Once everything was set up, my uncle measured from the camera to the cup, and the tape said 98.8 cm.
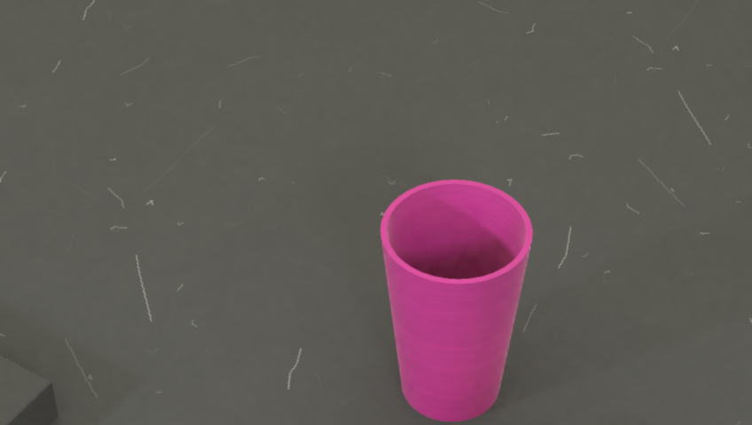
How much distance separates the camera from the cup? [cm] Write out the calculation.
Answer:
Depth ≈ 98.8 cm (as stated)
Answer: 98.8 cm
